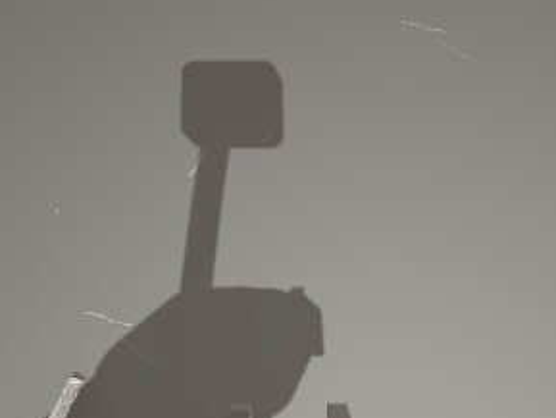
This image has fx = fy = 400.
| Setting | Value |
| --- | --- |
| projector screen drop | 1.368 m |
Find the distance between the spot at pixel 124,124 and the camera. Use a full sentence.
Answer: The distance between the lens and the spot at pixel 124,124 is 0.37 m.
